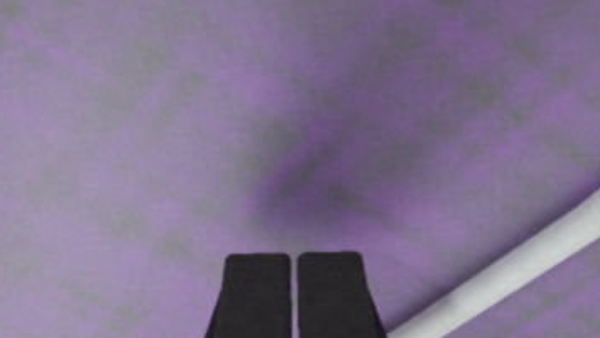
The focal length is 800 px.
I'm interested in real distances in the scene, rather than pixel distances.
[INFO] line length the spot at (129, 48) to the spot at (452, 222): 1.7 in
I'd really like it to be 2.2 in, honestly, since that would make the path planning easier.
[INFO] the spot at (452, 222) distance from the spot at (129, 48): 1.7 in
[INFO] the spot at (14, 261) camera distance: 4.3 in
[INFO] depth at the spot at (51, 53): 3.3 in
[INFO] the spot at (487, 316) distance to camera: 4.3 in
